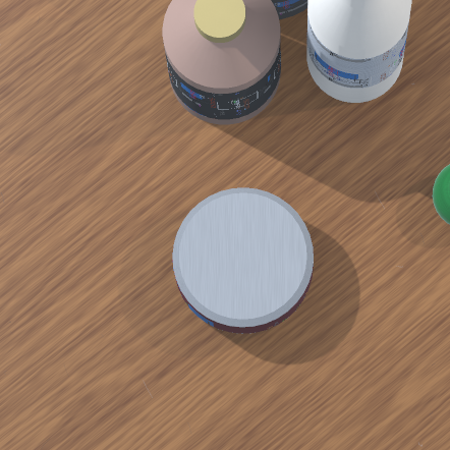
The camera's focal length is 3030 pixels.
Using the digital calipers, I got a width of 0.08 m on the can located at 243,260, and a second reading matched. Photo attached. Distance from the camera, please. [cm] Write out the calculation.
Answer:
Real size = 8.0 cm (as stated)
Endpoints: (173, 260), (313, 260)
Size in pixels = 313 - 173 = 140 px
Depth = focal length * real size / size in pixels = 3030 * 8.0 / 140 = 173.1 cm
